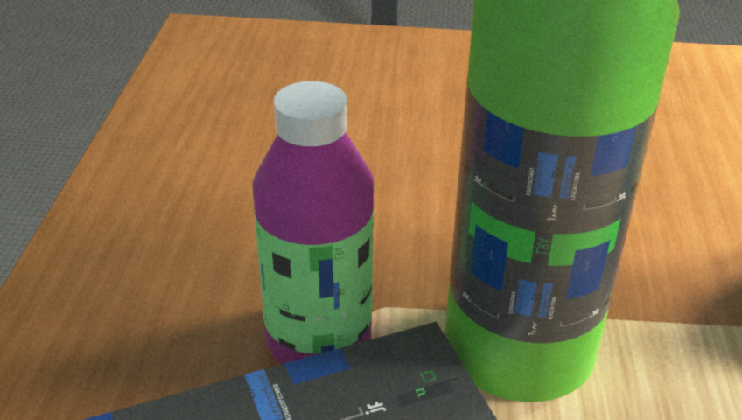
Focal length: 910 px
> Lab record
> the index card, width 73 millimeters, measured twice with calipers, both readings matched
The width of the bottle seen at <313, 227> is 52 millimeters.
